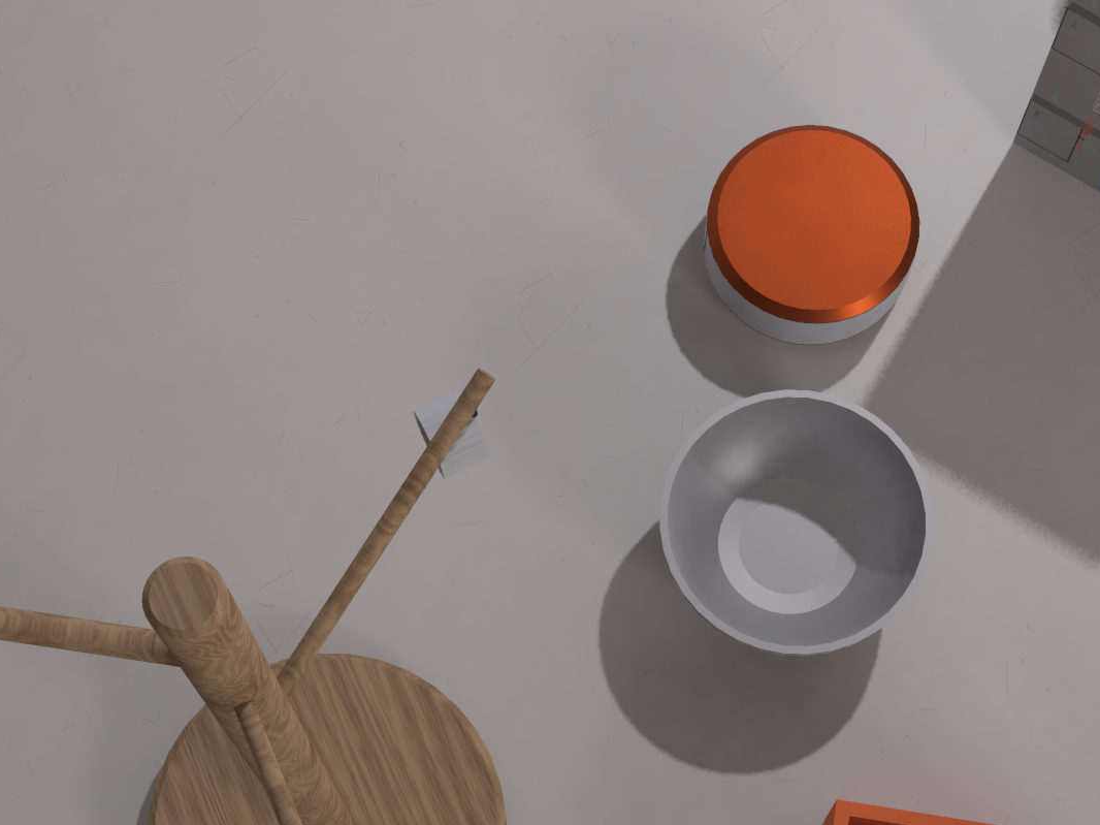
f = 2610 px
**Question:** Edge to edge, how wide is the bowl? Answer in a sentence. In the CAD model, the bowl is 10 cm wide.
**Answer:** In reality, the bowl is 10 cm wide.

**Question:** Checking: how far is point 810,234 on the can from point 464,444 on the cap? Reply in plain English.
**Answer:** Straight-line distance, point 810,234 on the can to point 464,444 on the cap: 28.8 cm.

